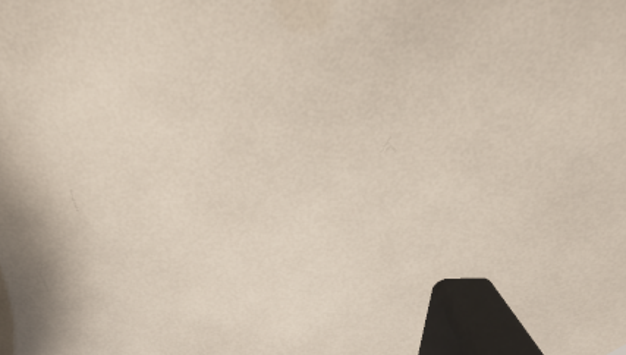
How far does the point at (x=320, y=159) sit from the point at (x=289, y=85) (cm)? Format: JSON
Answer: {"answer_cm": 1.6}
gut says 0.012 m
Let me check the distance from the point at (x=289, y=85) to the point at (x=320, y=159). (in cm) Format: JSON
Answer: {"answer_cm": 1.6}
